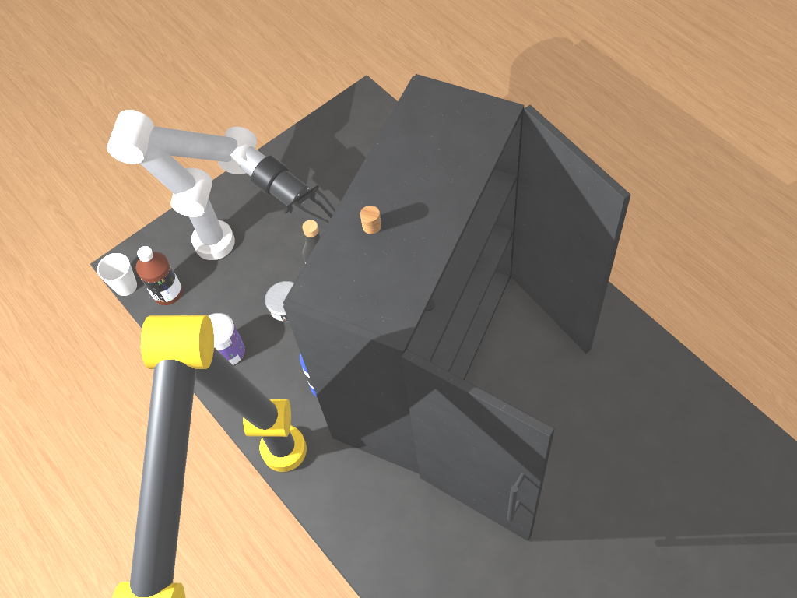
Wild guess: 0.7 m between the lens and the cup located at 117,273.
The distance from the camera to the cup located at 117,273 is 2 m.
